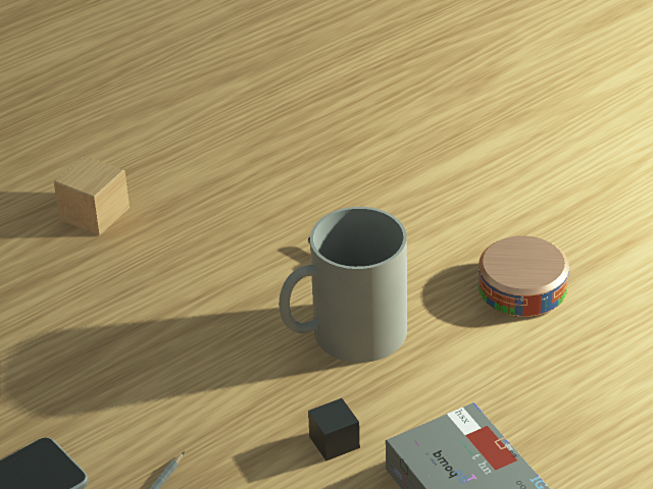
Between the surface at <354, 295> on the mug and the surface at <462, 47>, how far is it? 1.7 ft
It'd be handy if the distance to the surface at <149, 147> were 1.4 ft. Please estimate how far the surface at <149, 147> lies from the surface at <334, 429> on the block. 1.6 ft
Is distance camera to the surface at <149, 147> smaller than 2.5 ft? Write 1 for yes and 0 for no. 0
